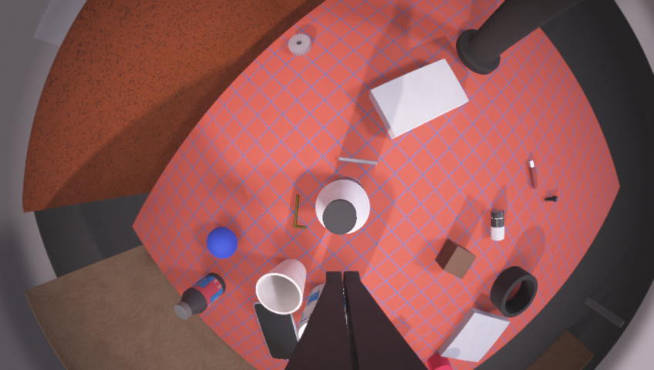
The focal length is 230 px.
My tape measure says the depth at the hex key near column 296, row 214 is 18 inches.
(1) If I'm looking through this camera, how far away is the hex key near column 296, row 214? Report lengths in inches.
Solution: 18 inches.
